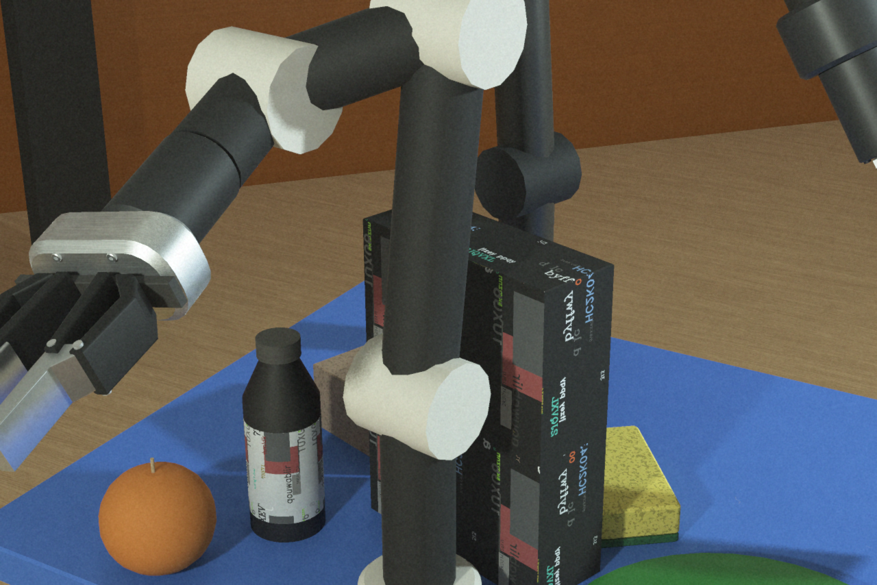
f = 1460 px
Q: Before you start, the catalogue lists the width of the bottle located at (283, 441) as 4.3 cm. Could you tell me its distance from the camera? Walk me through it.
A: Actual size ~ 4.3 cm (your figure)
Endpoints: (244, 436), (321, 433)
Size in the image = sqrt((321 - 244)**2 + (436 - 433)**2) = 77 px
Distance from the camera = focal length * actual size / size in the image = 1460 * 4.3 / 77 = 81.5 cm
